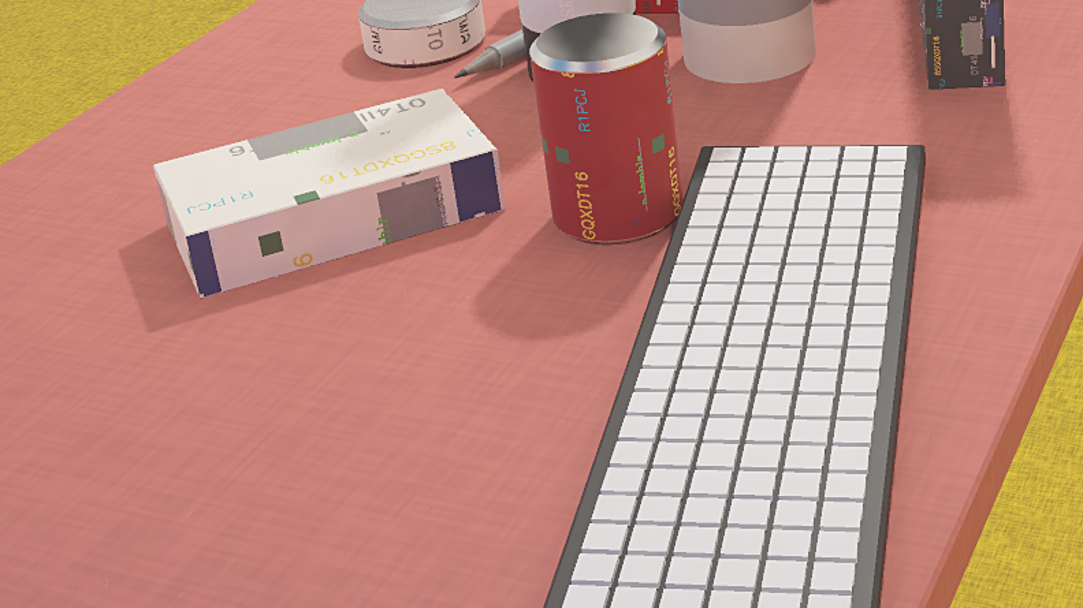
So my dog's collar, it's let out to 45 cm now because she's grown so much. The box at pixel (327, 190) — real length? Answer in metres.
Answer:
about 0.182 metres
